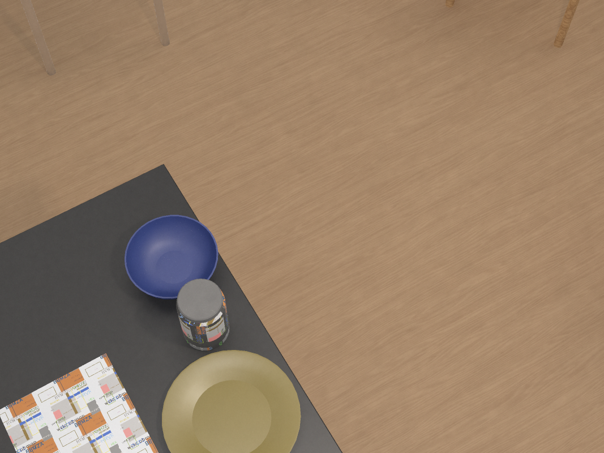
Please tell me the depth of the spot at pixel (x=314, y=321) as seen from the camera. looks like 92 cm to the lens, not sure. It's about 264 cm away.
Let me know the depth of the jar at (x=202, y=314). Around 159 cm.
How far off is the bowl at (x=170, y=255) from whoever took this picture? About 180 cm from the camera.
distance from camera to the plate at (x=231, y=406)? Roughly 166 cm.
